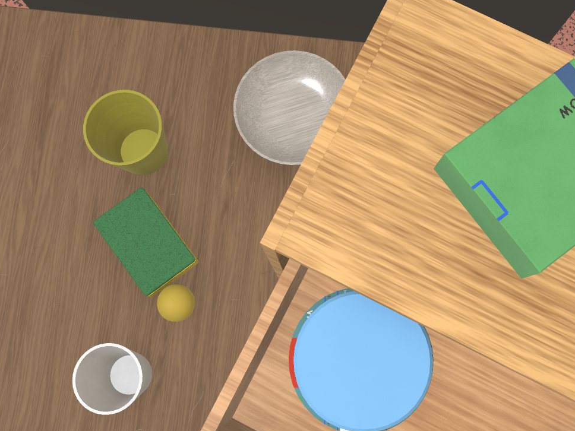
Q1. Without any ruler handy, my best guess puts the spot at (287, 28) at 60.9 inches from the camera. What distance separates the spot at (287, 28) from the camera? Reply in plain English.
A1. The distance from the camera to the spot at (287, 28) is 53.1 inches.

